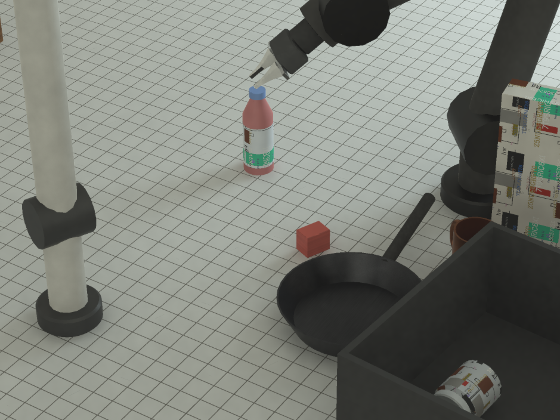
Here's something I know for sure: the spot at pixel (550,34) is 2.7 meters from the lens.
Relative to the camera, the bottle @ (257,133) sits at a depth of 2.29 meters.
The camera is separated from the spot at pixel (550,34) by 2.7 meters.
